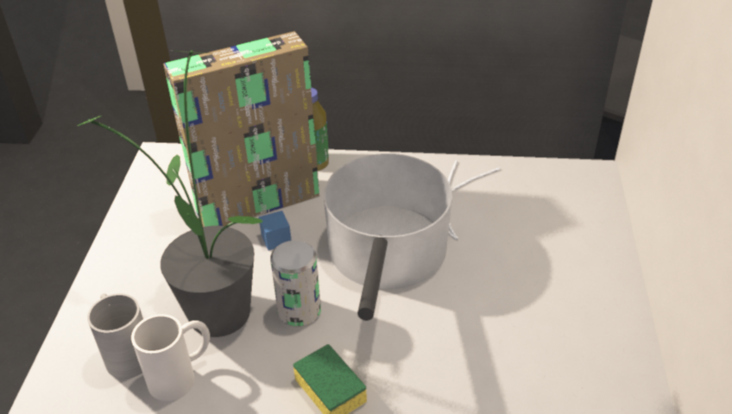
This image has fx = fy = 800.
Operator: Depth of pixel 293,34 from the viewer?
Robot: 123.9 centimetres
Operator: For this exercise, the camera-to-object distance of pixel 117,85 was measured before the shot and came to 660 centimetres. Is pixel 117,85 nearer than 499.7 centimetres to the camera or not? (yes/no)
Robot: no
